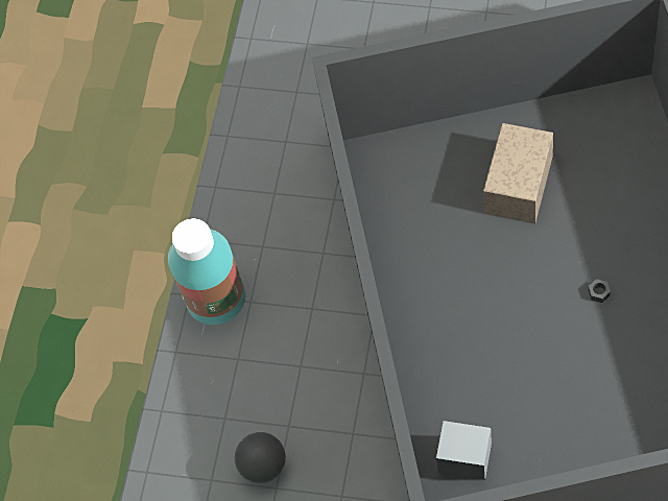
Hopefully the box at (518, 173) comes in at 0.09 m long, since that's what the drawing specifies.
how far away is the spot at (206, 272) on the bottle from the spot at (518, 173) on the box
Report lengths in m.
0.27
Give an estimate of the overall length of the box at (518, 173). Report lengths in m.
0.08
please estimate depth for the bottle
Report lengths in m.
1.25
